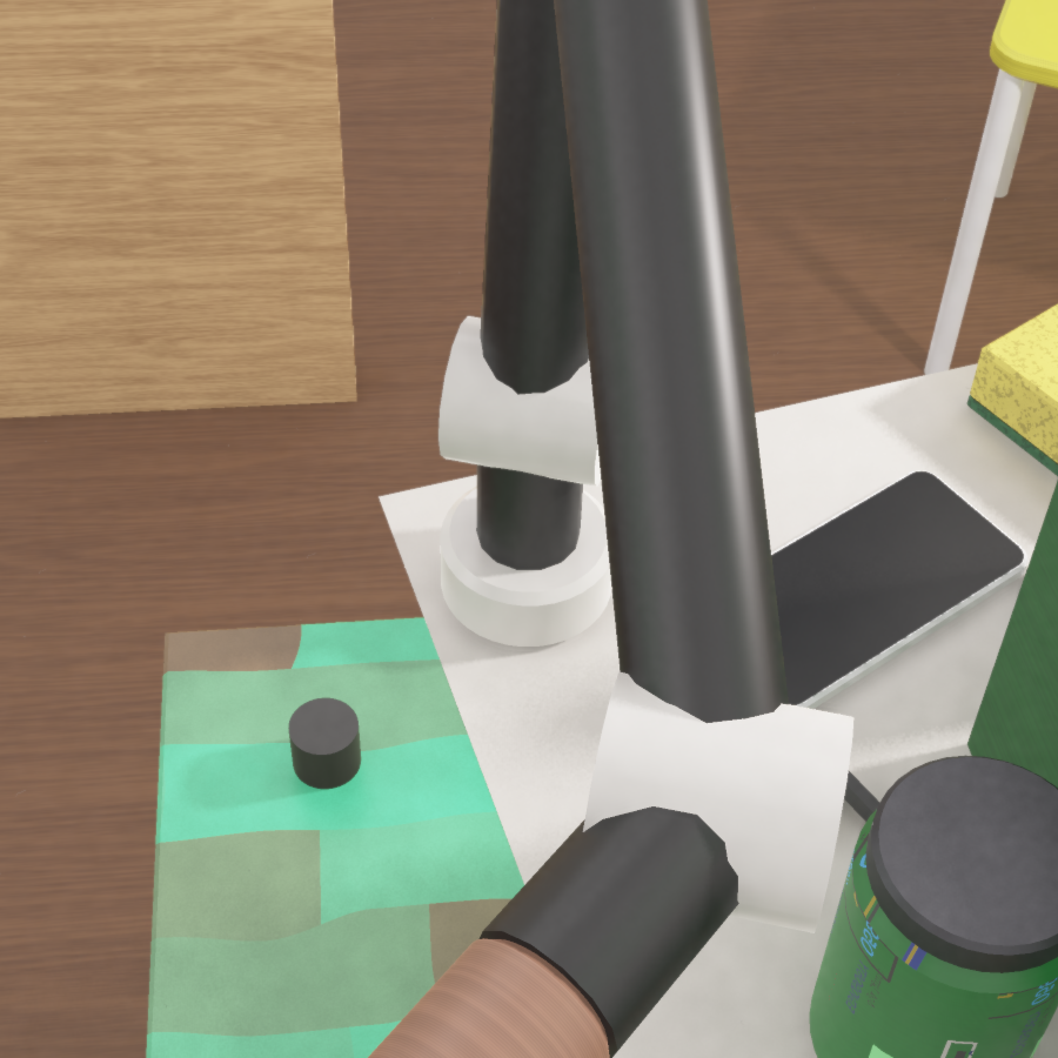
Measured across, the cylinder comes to 2.6 centimetres.
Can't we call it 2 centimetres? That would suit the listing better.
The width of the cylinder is 2.6 centimetres.
